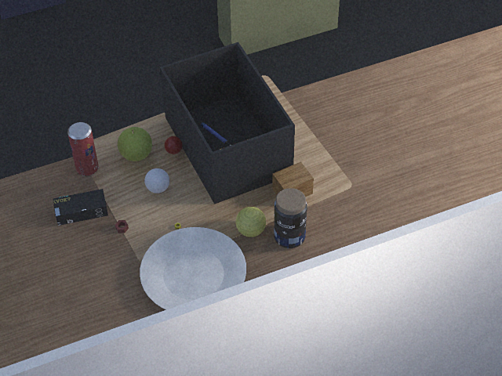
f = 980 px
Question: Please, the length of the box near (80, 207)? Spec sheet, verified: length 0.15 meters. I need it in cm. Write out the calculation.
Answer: True span = 15.0 cm (from the question)
There's nothing to calculate: the length is 15.0 cm.
